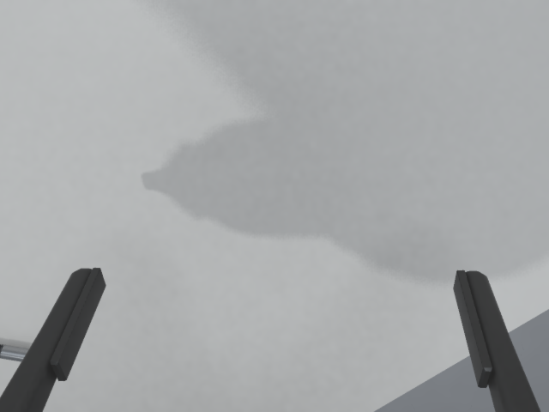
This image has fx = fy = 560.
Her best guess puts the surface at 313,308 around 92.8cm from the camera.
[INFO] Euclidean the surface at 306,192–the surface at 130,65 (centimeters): 5.7
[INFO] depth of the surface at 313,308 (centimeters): 18.7
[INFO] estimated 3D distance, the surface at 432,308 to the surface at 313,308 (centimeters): 3.9
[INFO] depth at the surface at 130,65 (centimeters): 13.9
